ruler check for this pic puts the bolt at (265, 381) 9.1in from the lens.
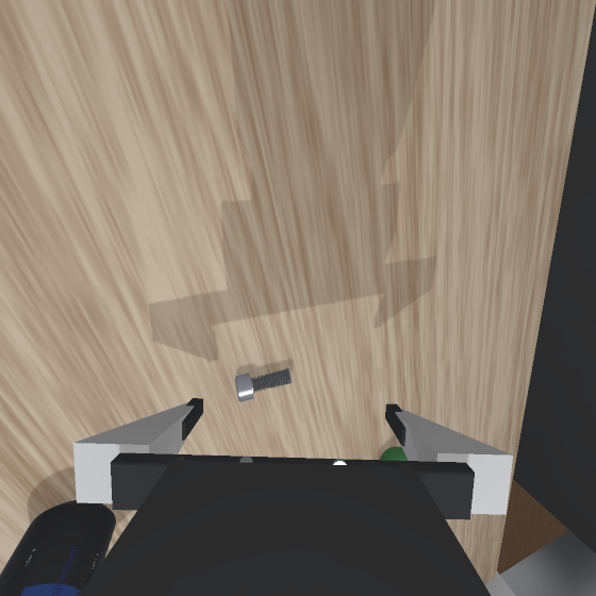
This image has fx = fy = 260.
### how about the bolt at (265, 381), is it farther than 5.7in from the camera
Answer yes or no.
yes

